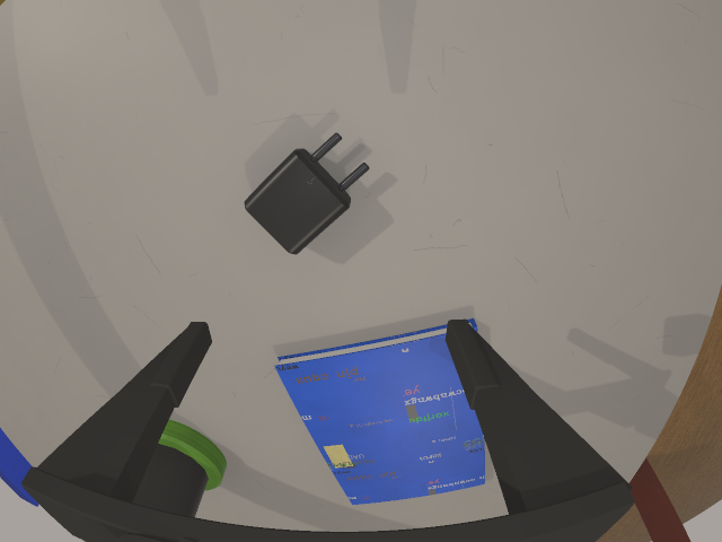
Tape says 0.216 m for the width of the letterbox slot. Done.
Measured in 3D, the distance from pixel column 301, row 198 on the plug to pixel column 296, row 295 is 0.065 m.
